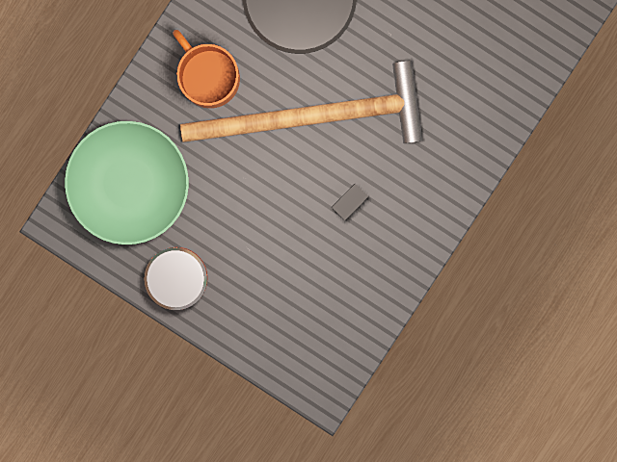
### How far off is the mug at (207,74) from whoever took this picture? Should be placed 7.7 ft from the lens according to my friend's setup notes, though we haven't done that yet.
9.4 ft

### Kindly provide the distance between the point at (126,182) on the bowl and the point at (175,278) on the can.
0.5 ft

